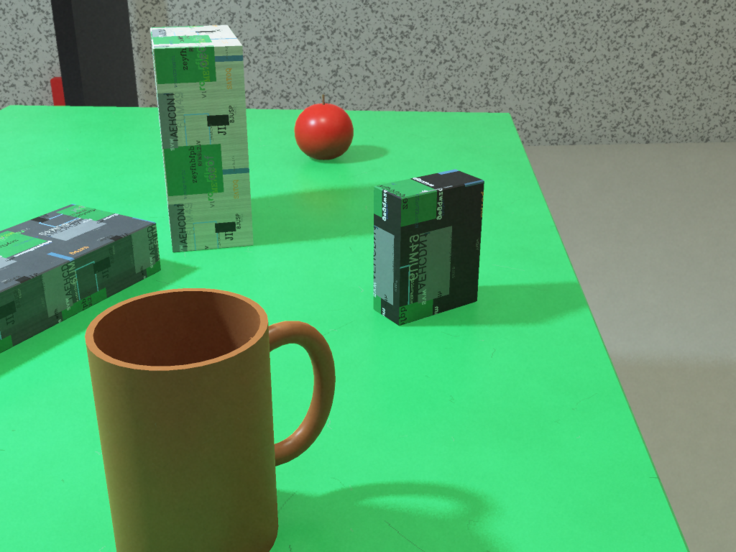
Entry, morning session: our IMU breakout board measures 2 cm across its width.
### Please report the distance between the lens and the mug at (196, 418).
approx. 31.3 cm

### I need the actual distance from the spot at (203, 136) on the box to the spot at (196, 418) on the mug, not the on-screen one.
approx. 36.3 cm

